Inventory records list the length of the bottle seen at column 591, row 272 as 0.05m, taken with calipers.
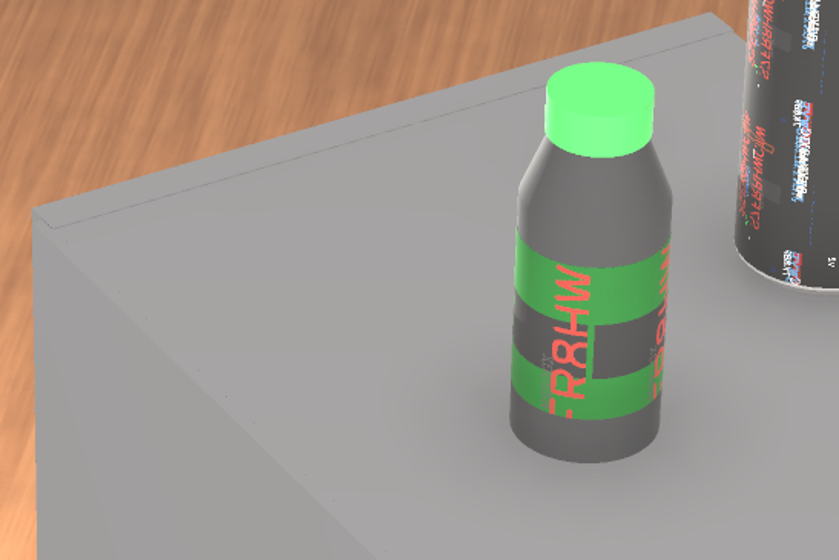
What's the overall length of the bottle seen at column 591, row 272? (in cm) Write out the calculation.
True size = 5.0 cm (your figure)
So the length is 5.0 cm.
